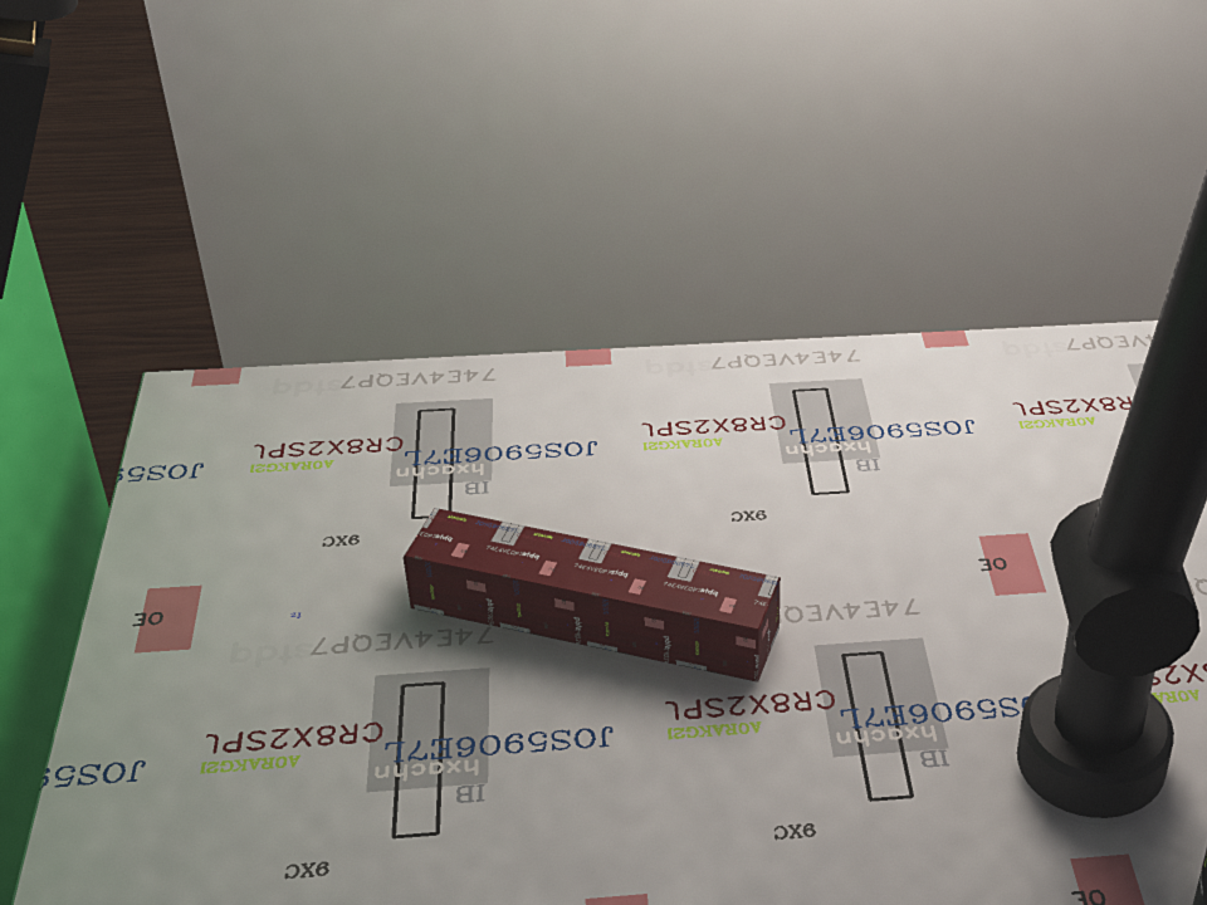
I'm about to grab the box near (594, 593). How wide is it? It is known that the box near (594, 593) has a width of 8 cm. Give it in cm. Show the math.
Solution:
Real size ≈ 8.0 cm (your figure)
Answer: 8.0 cm
